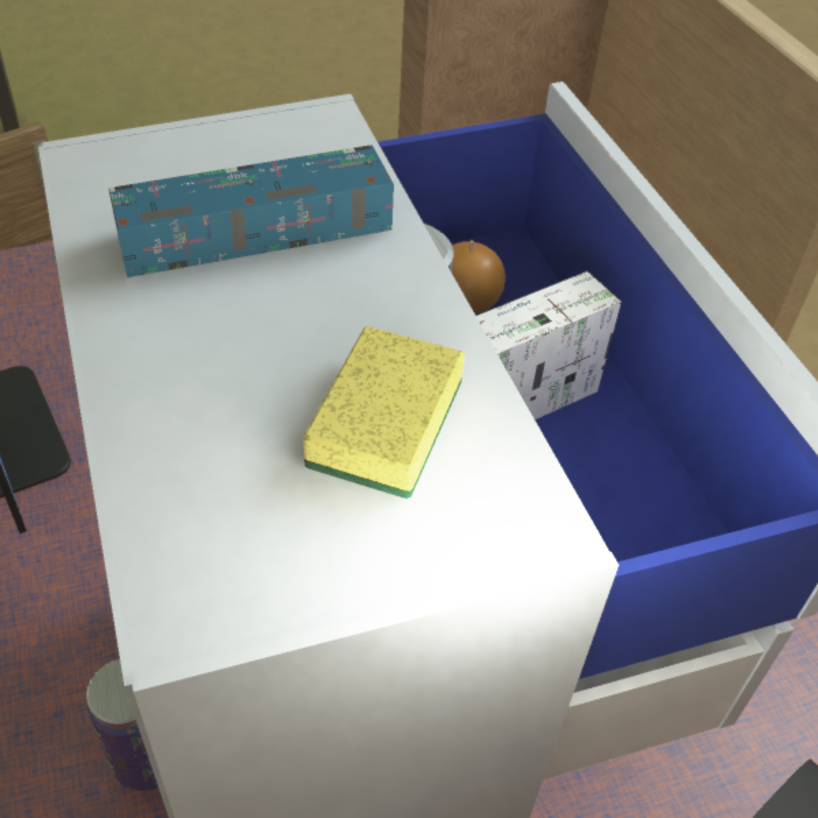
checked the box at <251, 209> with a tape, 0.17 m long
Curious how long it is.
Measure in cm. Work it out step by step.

Actual span: about 17.0 cm, as given
Answer: 17.0 cm
